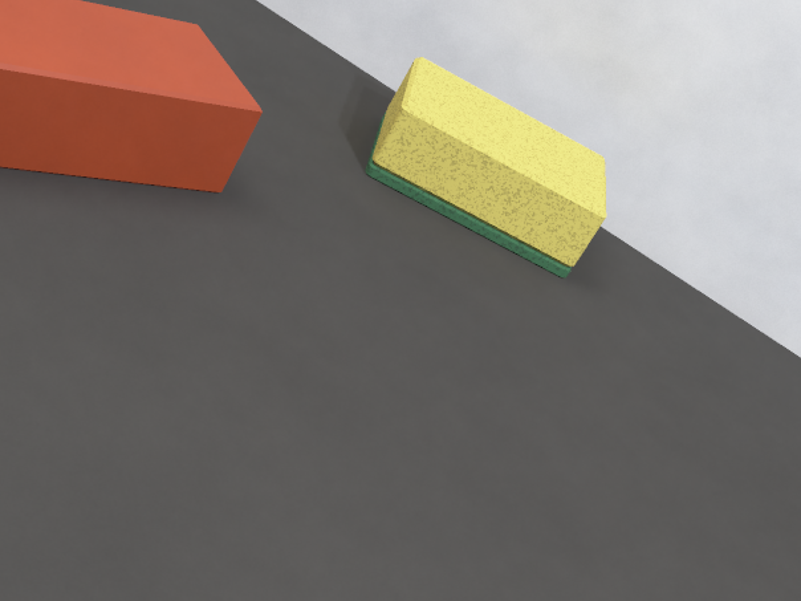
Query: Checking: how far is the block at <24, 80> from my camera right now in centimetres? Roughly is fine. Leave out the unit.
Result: 54
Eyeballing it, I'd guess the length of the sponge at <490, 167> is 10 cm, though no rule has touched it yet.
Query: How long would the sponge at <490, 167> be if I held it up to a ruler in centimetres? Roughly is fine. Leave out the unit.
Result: 11
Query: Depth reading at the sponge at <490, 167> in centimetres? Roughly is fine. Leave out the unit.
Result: 71
